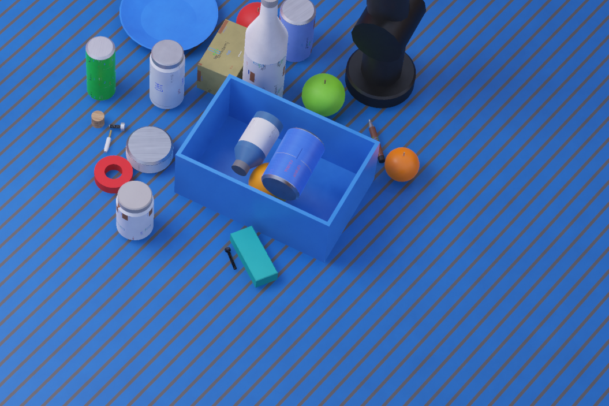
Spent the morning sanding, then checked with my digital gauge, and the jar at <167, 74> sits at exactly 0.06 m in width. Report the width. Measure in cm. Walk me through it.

Physical span ≈ 6.0 cm (your figure)
There's nothing to calculate: the width is 6.0 cm.
